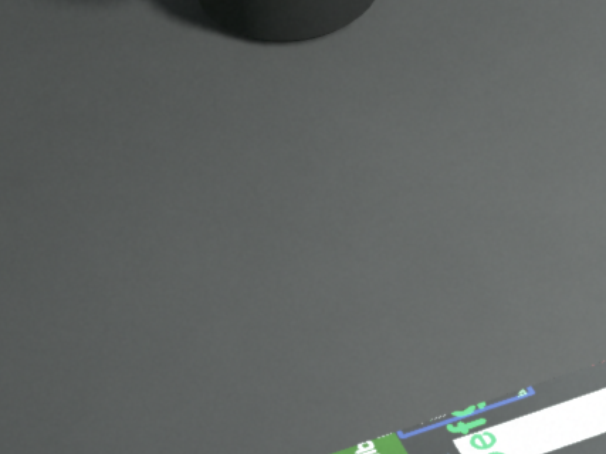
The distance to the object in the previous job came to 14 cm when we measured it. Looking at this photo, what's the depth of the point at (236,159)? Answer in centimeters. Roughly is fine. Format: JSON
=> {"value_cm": 131}
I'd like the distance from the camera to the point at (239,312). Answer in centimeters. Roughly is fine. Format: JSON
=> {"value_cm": 124}
